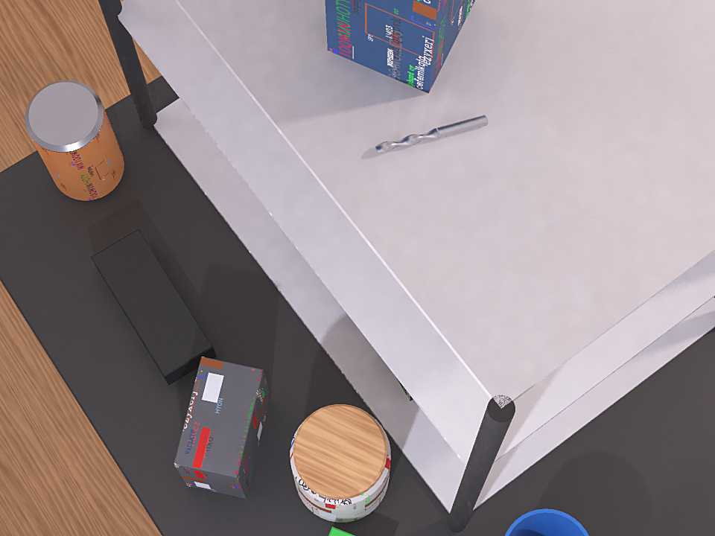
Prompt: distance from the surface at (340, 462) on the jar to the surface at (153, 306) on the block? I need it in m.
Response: approximately 0.237m

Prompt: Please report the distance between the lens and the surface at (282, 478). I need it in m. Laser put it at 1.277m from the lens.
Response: 1.277m

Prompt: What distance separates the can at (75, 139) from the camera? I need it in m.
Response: approximately 1.244m

